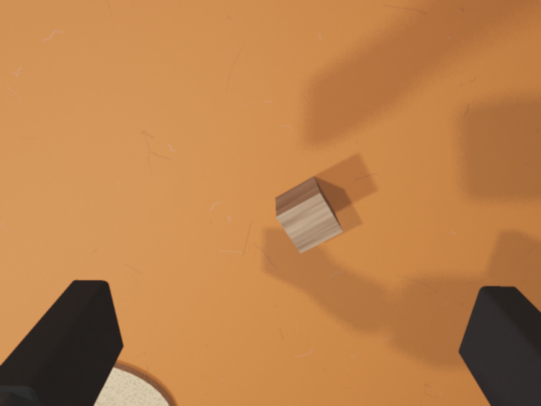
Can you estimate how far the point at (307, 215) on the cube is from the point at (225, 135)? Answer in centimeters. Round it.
5
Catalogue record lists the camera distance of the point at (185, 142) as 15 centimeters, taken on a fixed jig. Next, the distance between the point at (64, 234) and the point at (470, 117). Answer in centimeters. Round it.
20
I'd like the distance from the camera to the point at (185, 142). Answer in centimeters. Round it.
15
